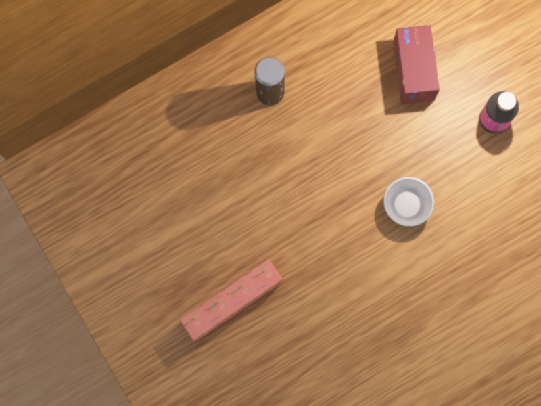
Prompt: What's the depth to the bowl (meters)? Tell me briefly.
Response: The depth is 2.02 m.

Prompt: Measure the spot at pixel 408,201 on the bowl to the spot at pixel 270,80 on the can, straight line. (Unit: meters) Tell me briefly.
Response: Around 0.34 m, point to point.

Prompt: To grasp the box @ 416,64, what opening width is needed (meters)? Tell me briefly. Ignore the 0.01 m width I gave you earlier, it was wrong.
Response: About 0.07 m.

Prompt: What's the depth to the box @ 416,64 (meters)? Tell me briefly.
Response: It's 2 m away.

